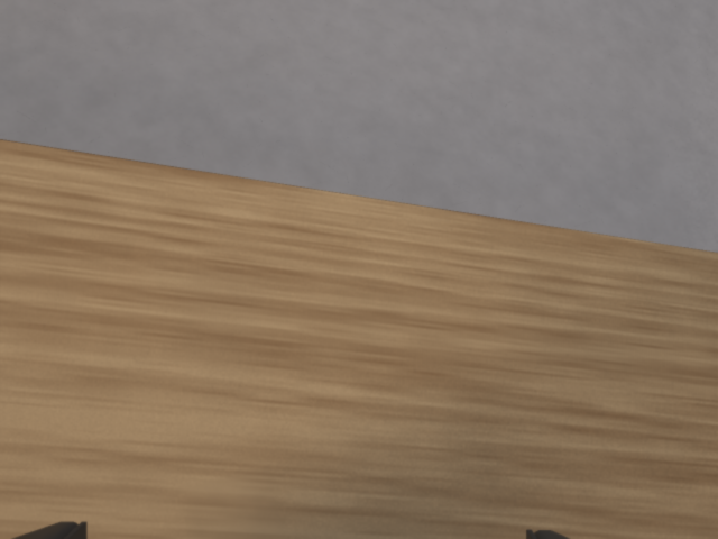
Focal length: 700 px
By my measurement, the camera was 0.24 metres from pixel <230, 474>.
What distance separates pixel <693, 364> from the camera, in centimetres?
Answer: 30.9 centimeters
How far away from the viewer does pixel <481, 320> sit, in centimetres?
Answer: 29.3 centimeters
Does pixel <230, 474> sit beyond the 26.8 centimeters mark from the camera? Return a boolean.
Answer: False
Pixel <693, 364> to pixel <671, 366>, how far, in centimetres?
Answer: 1.2 centimeters
